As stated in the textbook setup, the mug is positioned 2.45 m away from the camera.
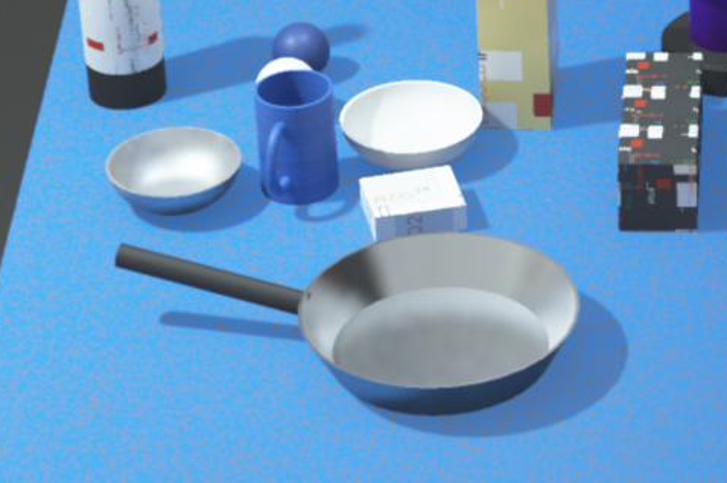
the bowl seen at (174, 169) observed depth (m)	2.51
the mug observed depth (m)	2.45
